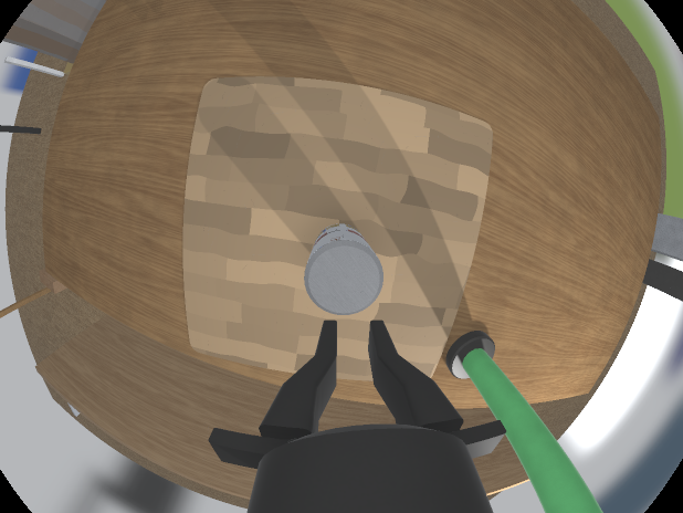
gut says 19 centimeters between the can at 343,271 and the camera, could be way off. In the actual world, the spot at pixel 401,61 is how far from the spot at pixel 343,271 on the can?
About 29.6 centimeters.
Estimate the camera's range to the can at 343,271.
About 19.8 centimeters.
